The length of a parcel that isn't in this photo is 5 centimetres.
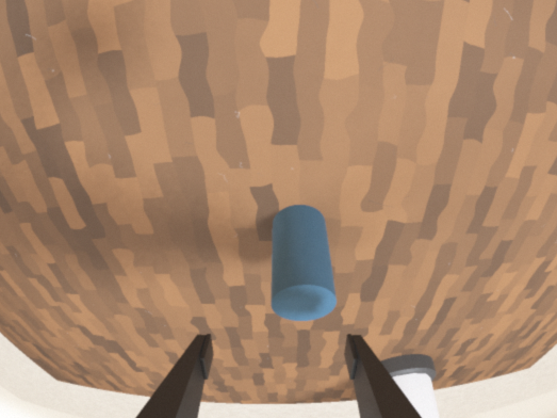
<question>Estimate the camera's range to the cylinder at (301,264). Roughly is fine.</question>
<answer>roughly 15 centimetres</answer>
